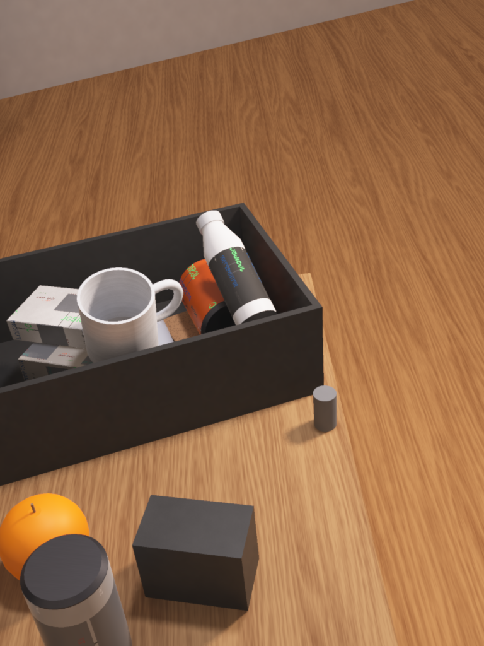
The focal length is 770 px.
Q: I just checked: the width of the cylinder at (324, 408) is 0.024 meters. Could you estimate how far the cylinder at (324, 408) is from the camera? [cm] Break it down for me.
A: Actual size ≈ 2.4 cm (given)
Edge pixels: (313, 408), (336, 408)
Apparent size = 336 - 313 = 23 px
Distance = focal length * actual size / apparent size = 770 * 2.4 / 23 = 80.3 cm
